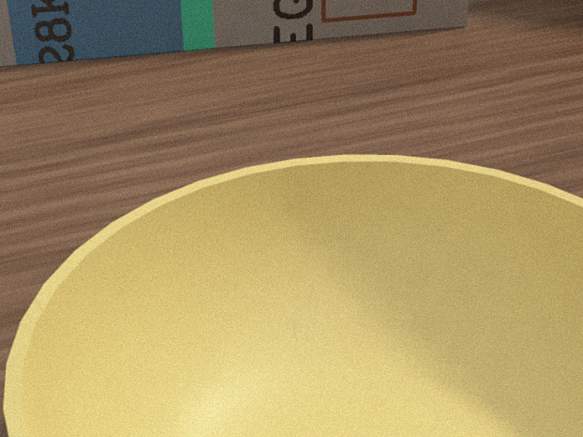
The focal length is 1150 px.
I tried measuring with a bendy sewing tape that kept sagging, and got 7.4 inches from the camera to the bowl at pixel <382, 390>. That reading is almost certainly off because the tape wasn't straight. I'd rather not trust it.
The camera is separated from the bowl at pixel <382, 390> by 10.4 inches.
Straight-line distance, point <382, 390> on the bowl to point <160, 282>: 2.2 inches.
